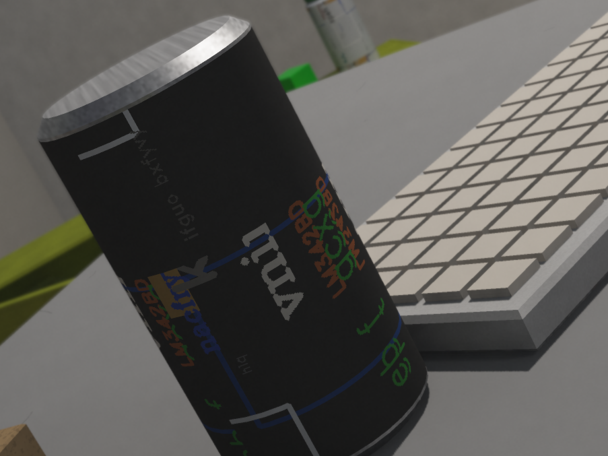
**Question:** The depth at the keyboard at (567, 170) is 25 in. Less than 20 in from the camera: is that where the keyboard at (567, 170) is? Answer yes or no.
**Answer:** no

